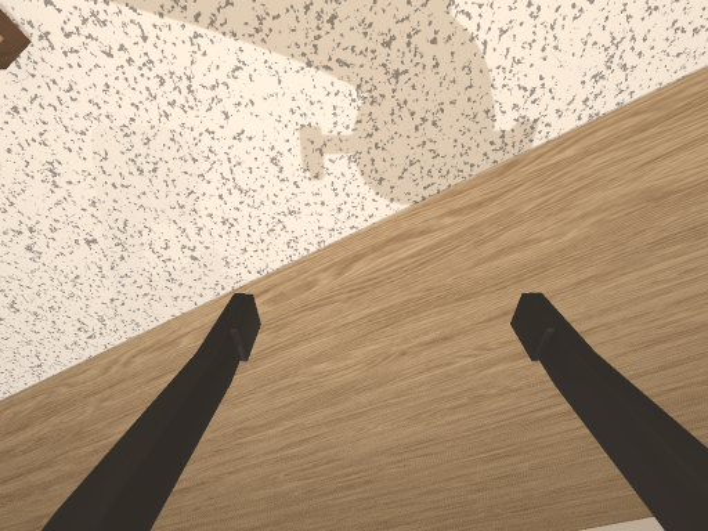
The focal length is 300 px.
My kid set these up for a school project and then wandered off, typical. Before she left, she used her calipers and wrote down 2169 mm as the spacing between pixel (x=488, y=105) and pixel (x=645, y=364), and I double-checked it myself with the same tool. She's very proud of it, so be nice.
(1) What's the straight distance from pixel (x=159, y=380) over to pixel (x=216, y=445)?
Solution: Approximately 689 mm
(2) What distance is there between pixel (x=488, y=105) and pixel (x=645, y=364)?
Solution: 2169 mm
